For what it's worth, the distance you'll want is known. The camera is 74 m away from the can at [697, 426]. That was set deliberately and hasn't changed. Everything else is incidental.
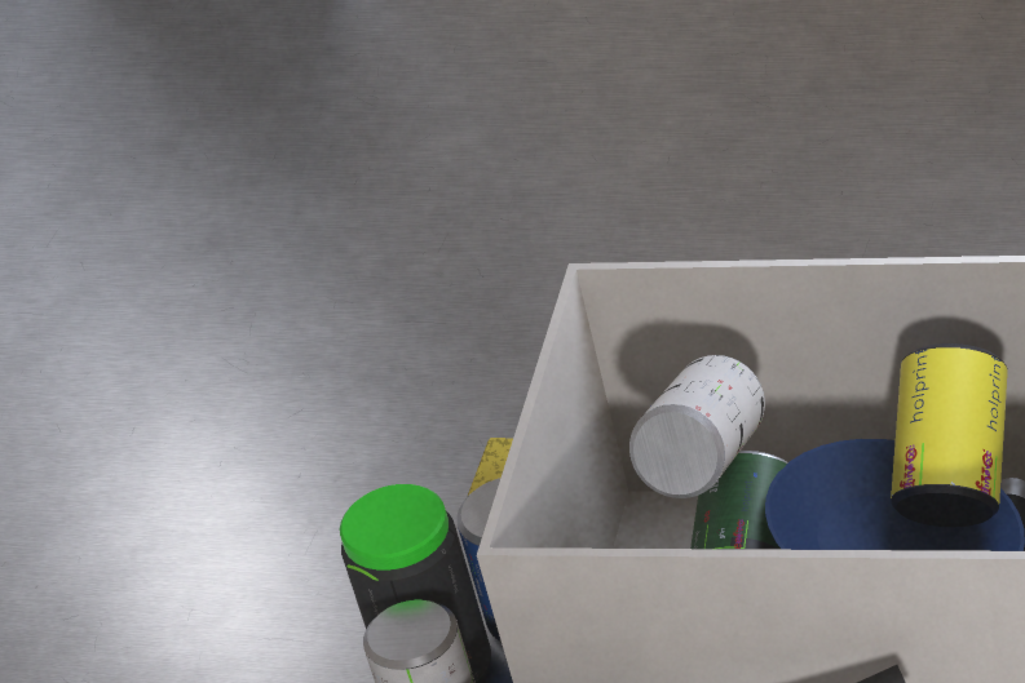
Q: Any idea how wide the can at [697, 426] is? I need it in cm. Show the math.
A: 74 m can't be right, so I'll go by the picture.
Depth ~ 202.2 cm
Edges: (661, 395), (734, 457)
Span in pixels = sqrt((734 - 661)**2 + (457 - 395)**2) = 96 px
Focal length ~ 3040 px
Real span = depth * span in pixels / focal length = 202.2 * 96 / 3040 = 6.4 cm
